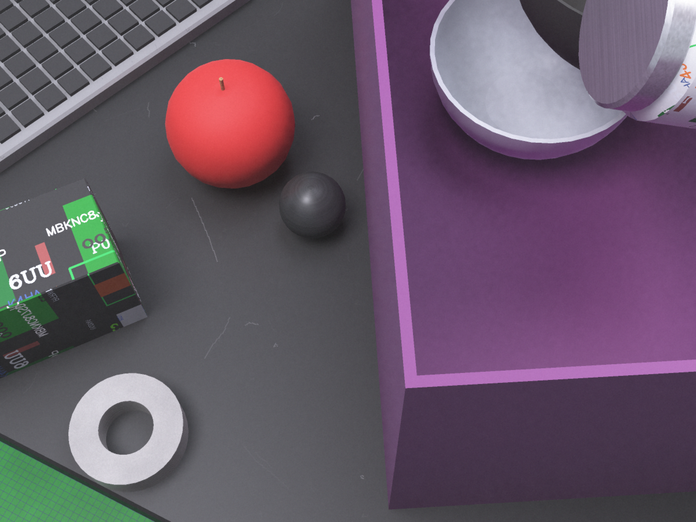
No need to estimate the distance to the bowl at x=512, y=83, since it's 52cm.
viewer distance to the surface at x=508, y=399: 28.6cm
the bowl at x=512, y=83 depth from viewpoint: 52cm
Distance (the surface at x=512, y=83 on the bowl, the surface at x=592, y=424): 25.4cm
